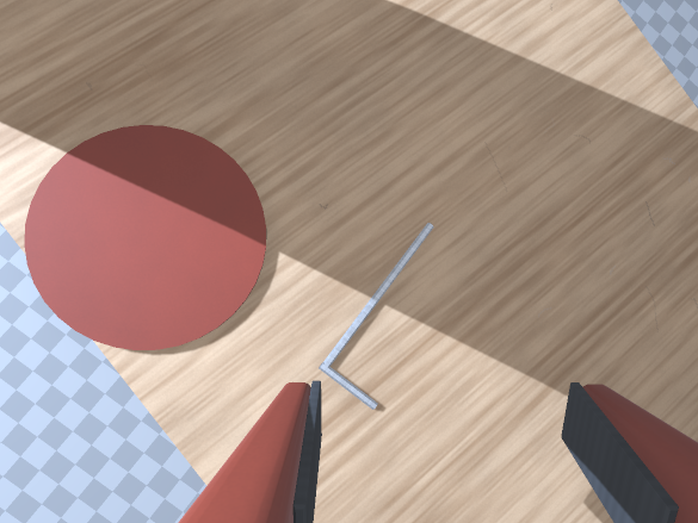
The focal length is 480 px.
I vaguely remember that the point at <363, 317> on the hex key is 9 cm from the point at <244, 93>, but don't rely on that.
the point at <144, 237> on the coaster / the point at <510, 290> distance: 16 cm
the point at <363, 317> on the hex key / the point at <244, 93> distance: 11 cm
